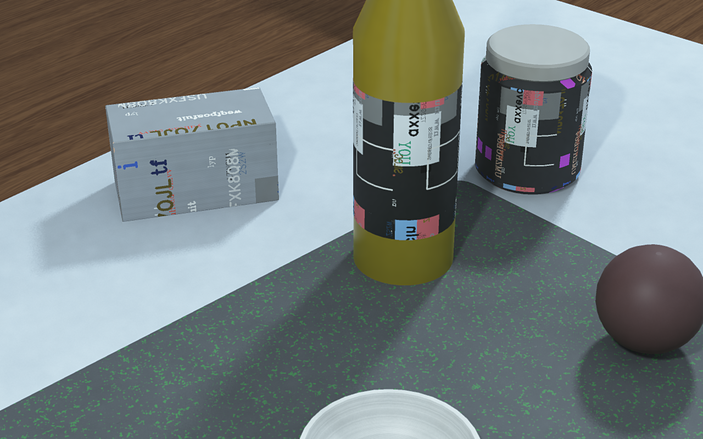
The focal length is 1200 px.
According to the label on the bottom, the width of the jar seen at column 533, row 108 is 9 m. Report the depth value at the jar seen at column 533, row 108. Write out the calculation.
9 m can't be right, so I'll go by the picture.
Physical size ~ 8.7 cm
Edge pixels: (478, 105), (587, 113)
Size in pixels = sqrt((587 - 478)**2 + (113 - 105)**2) = 109 px
Depth = focal length * physical size / size in pixels = 1200 * 8.7 / 109 = 95.8 cm
